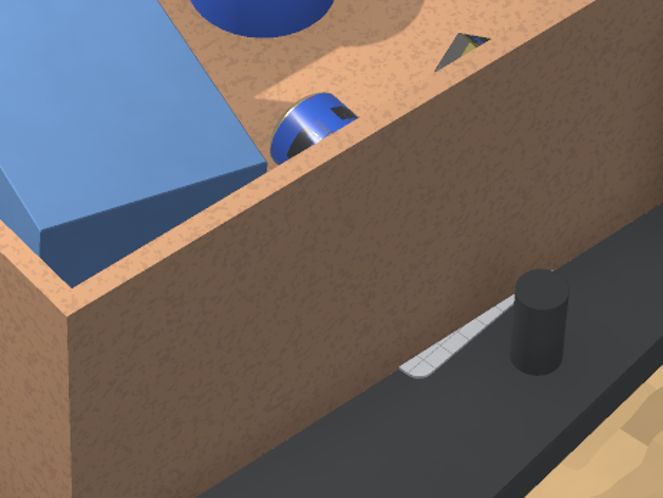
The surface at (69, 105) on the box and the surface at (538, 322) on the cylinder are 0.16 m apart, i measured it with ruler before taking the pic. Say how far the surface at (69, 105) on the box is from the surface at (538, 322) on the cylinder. It comes to 0.16 m.
